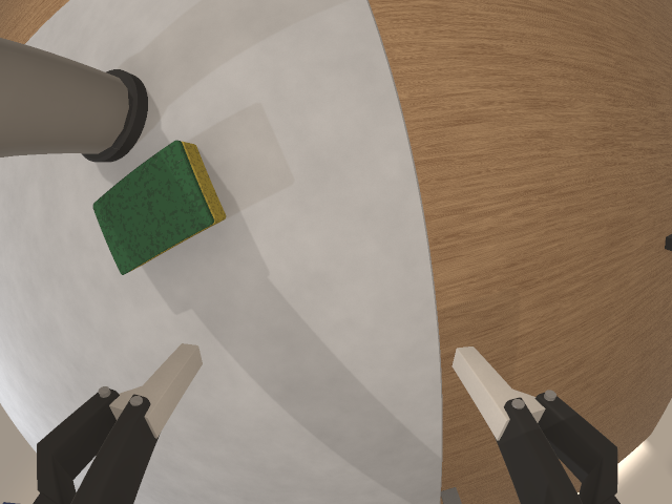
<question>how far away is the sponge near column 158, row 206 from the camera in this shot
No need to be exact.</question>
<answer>0.19 m</answer>
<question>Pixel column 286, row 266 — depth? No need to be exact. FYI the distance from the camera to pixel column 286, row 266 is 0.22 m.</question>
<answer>0.22 m</answer>
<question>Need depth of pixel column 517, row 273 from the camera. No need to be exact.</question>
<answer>0.98 m</answer>
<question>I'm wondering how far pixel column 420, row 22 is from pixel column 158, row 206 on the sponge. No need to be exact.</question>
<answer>1.06 m</answer>
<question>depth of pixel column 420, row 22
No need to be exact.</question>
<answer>0.75 m</answer>
